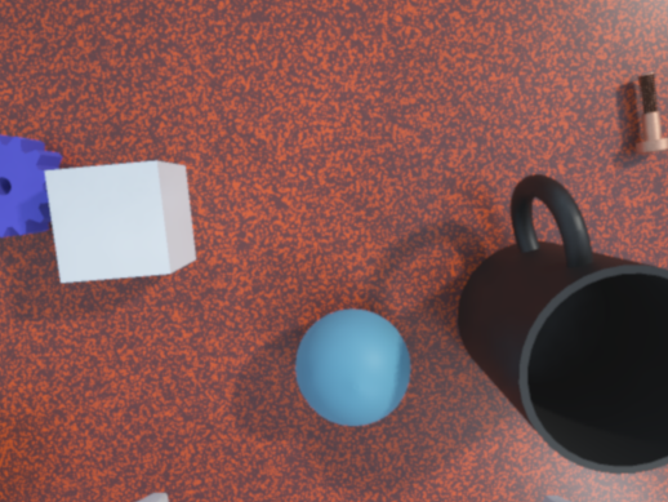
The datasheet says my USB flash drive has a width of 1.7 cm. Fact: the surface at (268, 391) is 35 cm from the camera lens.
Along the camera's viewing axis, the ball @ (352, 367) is 28 cm out.
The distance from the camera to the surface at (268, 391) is 35 cm.
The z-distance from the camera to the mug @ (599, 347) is 34 cm.
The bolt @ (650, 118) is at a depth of 32 cm.
